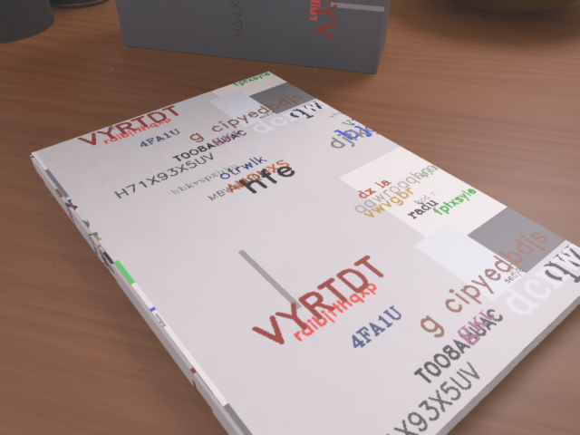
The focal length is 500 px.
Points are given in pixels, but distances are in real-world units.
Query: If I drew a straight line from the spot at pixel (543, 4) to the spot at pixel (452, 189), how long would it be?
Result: Measured point to point, the spot at pixel (543, 4) and the spot at pixel (452, 189) are 250 mm apart.
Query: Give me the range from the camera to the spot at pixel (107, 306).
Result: The z-distance from the camera to the spot at pixel (107, 306) is 180 mm.
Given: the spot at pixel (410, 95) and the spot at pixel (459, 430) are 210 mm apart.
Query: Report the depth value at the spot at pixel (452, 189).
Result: In camera coordinates, the spot at pixel (452, 189) has a depth of 219 mm.
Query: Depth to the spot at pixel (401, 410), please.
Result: The range from the camera to the spot at pixel (401, 410) is 142 mm.
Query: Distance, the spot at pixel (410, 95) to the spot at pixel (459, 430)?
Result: Going straight from the spot at pixel (410, 95) to the spot at pixel (459, 430) covers 210 mm.
